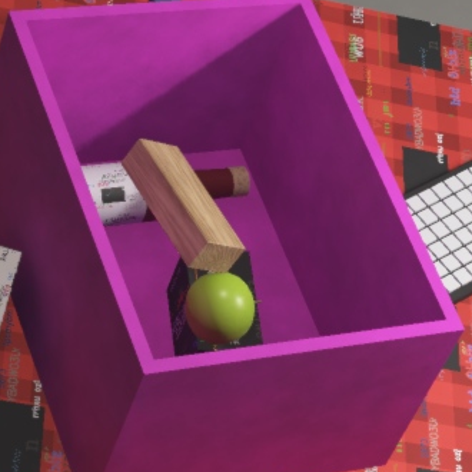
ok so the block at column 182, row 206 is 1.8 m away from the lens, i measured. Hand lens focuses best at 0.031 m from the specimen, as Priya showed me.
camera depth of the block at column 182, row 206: 1.8 m
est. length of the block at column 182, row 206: 0.13 m
